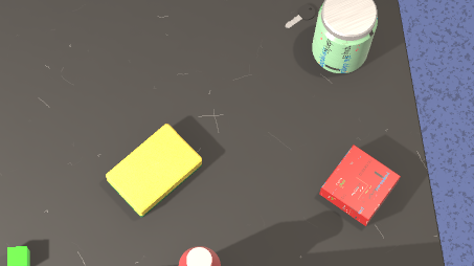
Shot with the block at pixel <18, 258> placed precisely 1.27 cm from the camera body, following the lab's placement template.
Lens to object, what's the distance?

1.27 cm can't be right. It looks like about 1.27 meters.

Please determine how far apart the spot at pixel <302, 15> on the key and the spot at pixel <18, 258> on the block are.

0.52 meters

